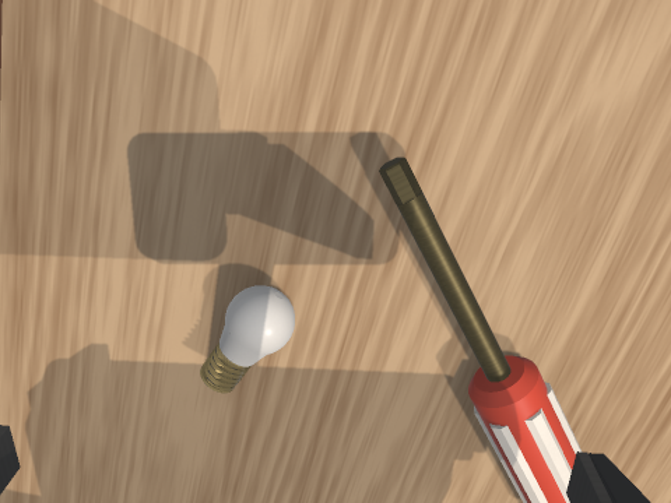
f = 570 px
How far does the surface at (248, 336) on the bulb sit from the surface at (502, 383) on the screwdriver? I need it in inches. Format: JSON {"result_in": 2.9}
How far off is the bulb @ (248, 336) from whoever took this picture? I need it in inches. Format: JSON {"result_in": 6}
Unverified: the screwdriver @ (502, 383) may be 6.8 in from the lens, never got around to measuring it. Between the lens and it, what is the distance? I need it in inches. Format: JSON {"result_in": 6.3}
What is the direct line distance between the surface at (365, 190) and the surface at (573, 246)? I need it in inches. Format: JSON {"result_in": 2.4}
